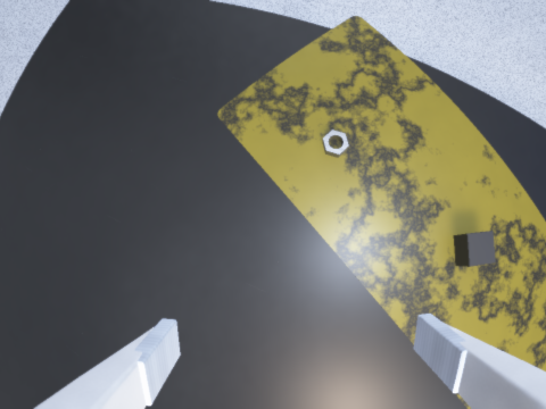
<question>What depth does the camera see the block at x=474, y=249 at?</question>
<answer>~28.6 centimetres</answer>
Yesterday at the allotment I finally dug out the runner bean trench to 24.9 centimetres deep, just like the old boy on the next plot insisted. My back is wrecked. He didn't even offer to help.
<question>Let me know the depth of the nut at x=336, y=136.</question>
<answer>~34.5 centimetres</answer>
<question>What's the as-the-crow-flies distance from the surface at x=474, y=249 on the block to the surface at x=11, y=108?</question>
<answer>~72.8 centimetres</answer>
